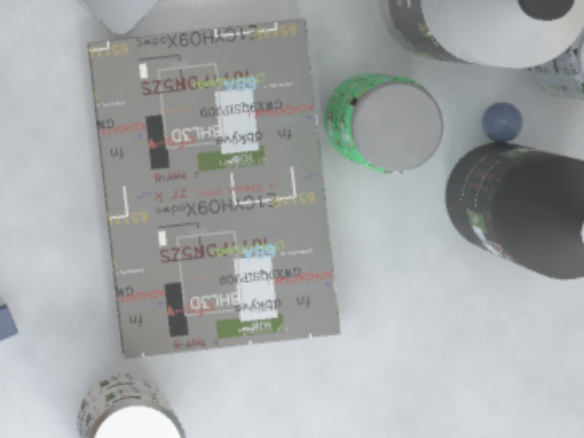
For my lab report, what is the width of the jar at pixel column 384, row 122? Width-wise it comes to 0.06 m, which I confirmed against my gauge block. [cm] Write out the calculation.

True size ≈ 6.0 cm, as given
No estimate is needed, so the answer is 6.0 cm.
